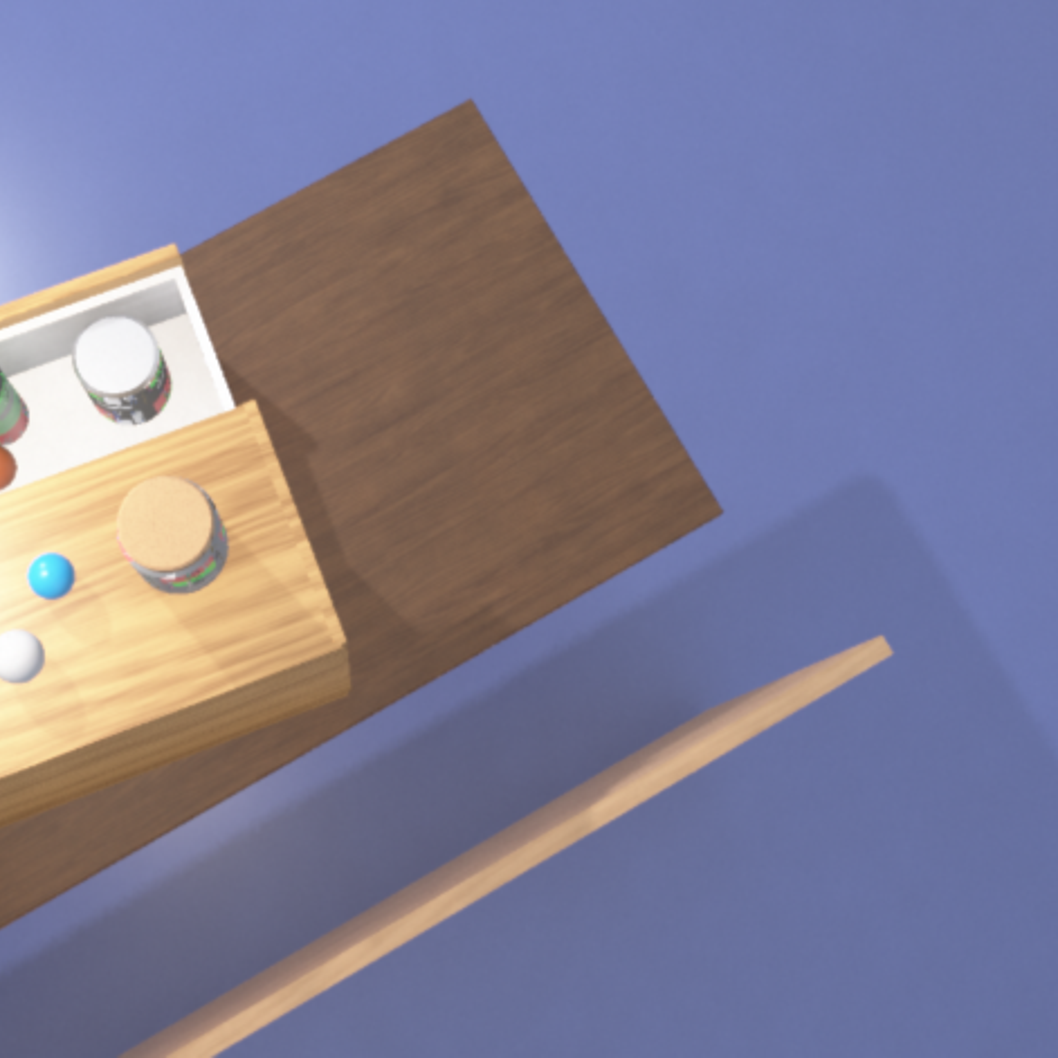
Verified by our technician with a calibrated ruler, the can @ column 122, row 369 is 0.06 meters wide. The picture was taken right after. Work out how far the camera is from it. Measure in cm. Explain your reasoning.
Actual size = 6.0 cm, as given
Edge pixels: (87, 387), (161, 350)
Apparent size = √((161 - 87)² + (387 - 350)²) = 83 px
Focal length ≈ 1880 px
Distance = focal length · actual size / apparent size = 1880 · 6.0 / 83 = 135.9 cm
